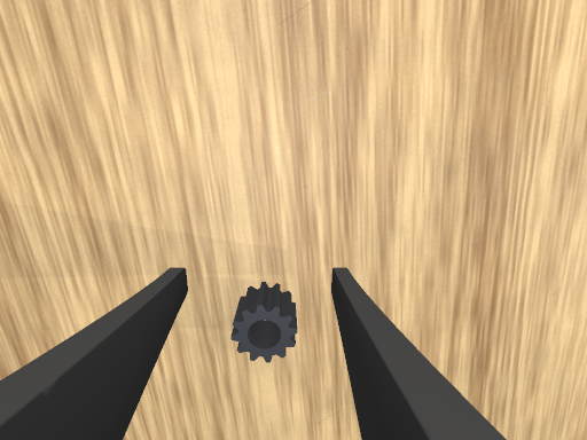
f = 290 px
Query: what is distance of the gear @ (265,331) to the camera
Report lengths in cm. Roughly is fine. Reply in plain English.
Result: About 13 cm from the camera.
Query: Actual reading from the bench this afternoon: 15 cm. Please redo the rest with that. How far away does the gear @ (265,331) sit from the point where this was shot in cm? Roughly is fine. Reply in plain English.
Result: It's 15 cm.
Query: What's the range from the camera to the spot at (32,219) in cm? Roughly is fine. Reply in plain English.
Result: 14 cm.
